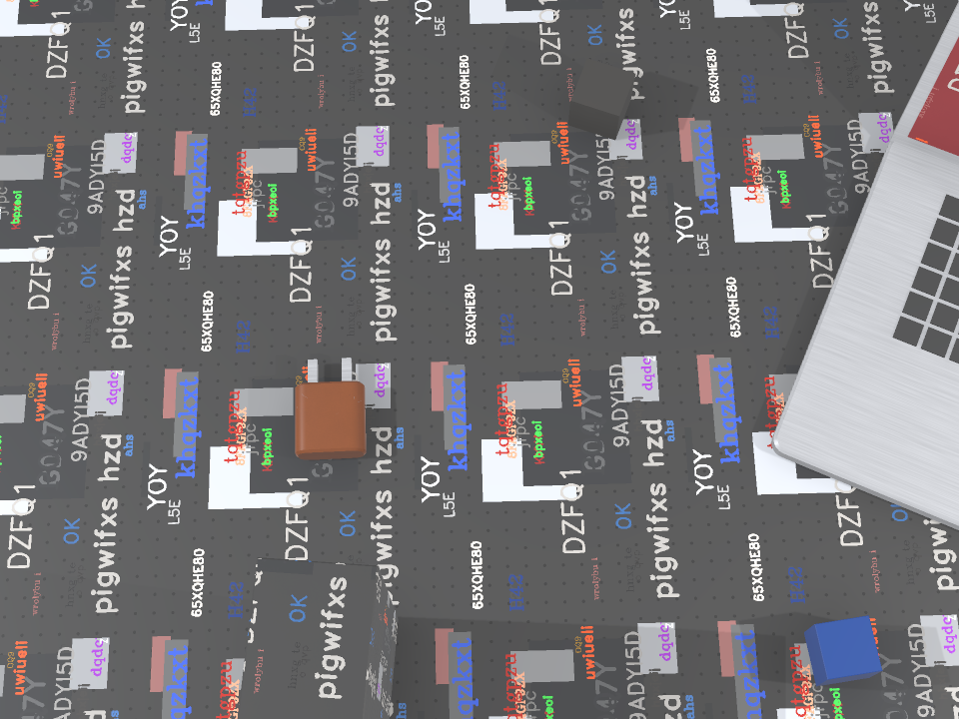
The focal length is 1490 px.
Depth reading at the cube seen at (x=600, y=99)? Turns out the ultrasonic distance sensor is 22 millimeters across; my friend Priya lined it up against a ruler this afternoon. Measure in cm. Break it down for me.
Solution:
Physical size ≈ 3.7 cm
Opposite edges: (575, 90), (627, 107)
Size in pixels = √((627 − 575)² + (107 − 90)²) = 55 px
Distance from the camera = focal length × physical size ÷ size in pixels = 1490 × 3.7 ÷ 55 = 100.2 cm
